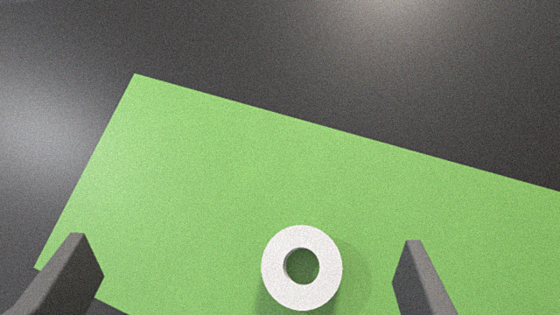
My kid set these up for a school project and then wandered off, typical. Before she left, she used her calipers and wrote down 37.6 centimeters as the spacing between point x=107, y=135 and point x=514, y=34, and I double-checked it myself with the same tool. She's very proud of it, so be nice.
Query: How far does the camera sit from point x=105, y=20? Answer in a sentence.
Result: Along the camera's viewing axis, point x=105, y=20 is 37.4 centimeters out.
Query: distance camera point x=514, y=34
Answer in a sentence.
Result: Point x=514, y=34 is at a depth of 29.4 centimeters.
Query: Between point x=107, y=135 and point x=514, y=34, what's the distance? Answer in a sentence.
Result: Measured in 3D, the distance from point x=107, y=135 to point x=514, y=34 is 37.6 centimeters.
